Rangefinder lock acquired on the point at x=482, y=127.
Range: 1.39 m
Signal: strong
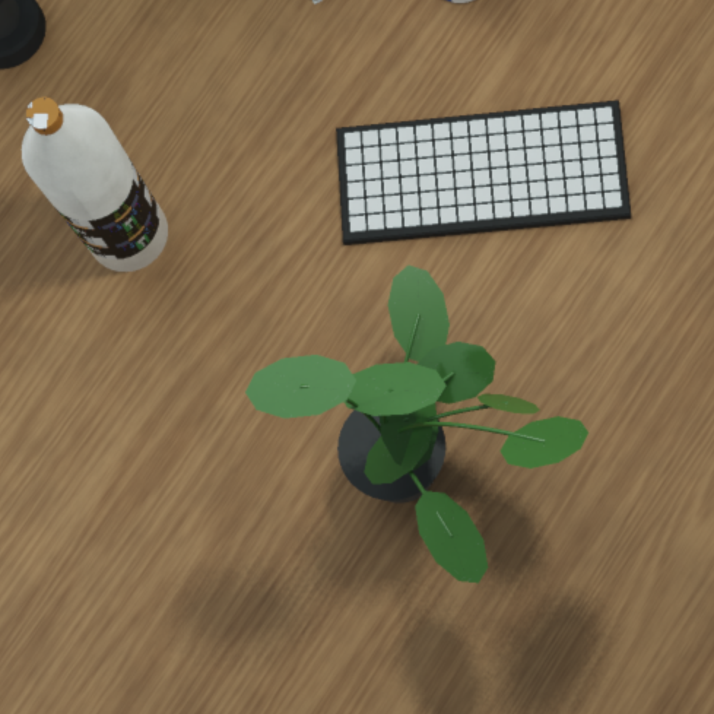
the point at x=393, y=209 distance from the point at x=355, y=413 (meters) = 0.2
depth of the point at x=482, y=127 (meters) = 1.39
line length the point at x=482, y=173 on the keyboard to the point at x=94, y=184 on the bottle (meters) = 0.33
